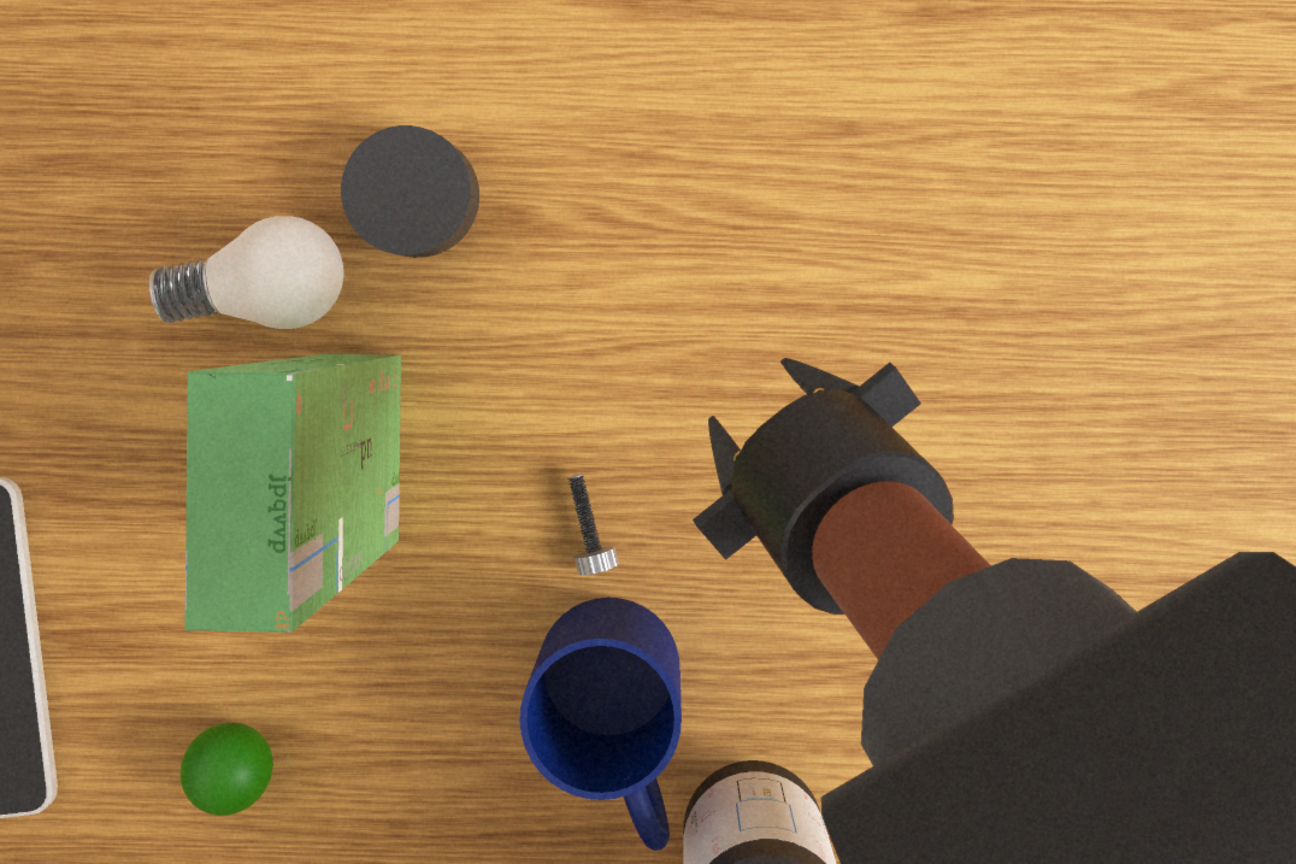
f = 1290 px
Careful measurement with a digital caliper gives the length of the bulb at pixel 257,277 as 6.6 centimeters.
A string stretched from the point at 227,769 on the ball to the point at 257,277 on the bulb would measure 16.9 centimeters.
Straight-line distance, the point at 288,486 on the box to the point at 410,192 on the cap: 14.2 centimeters.
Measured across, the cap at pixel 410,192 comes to 4.8 centimeters.
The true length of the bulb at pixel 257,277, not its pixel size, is 6.6 centimeters.
